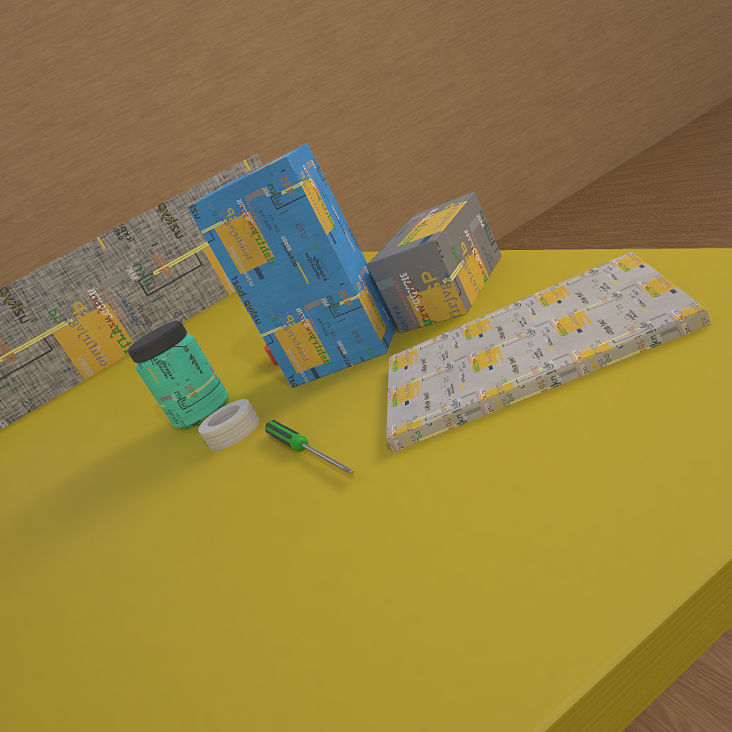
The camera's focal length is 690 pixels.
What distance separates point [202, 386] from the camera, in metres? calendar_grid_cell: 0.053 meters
That's 0.674 meters.
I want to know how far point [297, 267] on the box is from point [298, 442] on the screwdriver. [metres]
Just about 0.165 meters.
